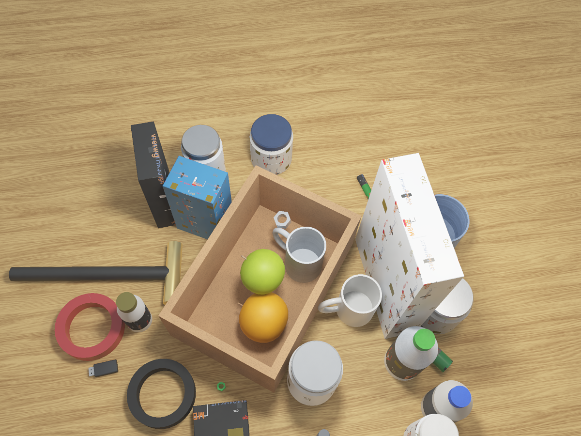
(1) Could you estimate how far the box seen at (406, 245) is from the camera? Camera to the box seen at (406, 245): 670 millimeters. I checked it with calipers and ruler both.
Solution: 670 millimeters
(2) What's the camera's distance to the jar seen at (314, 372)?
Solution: 727 millimeters
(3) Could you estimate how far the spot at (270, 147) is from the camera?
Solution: 888 millimeters
